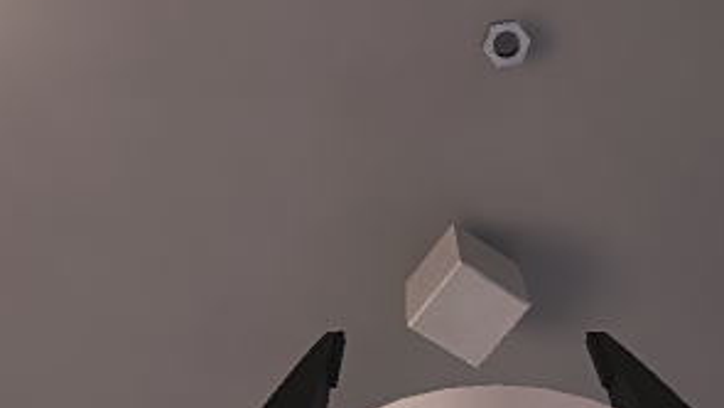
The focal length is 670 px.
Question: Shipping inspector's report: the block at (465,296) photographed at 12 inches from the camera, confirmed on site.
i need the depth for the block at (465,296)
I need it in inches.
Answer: 12

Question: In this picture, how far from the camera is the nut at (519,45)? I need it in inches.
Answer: 11.5

